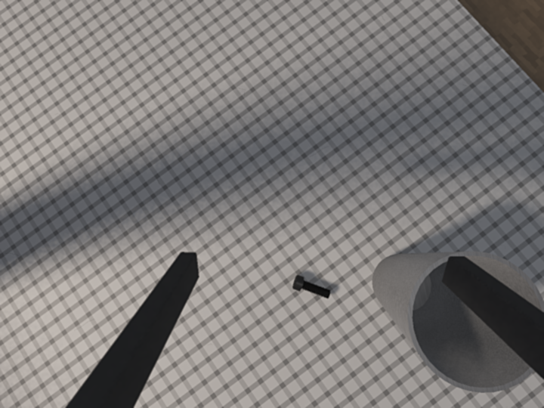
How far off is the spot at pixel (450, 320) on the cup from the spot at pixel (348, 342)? Just about 9.7 centimetres.
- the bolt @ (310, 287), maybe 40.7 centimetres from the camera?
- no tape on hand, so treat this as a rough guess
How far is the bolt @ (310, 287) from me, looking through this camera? Estimated at 24.4 centimetres.
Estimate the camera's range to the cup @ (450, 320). The camera is 21.1 centimetres from the cup @ (450, 320).
